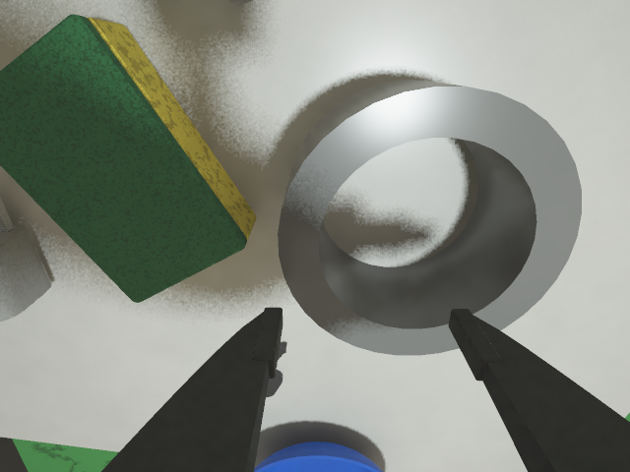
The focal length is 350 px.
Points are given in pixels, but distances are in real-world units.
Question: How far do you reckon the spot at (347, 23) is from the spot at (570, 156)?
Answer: 9.2 centimeters

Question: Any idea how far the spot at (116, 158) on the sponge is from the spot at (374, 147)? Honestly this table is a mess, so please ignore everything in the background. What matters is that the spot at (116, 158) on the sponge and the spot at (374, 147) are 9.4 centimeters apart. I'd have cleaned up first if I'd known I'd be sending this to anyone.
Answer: 9.4 centimeters

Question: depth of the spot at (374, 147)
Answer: 10.8 centimeters

